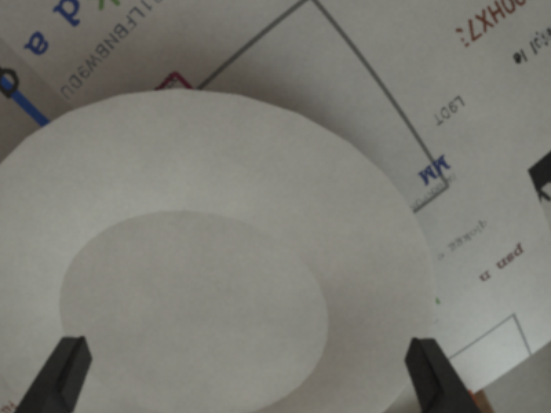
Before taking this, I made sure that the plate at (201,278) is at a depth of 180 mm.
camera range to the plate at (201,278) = 180 mm.
